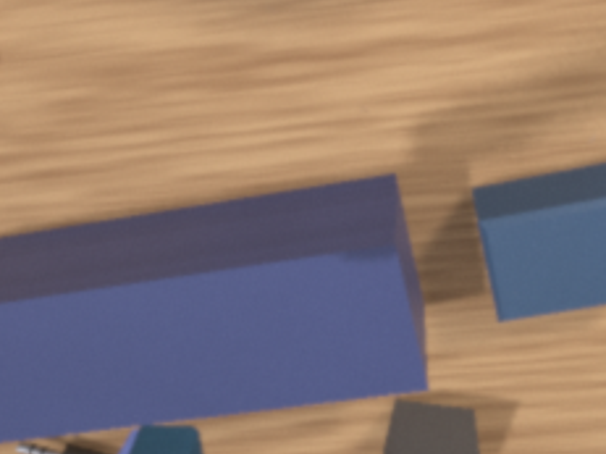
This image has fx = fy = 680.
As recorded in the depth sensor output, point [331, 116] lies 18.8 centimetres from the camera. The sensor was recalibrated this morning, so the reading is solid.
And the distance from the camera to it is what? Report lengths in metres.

0.188

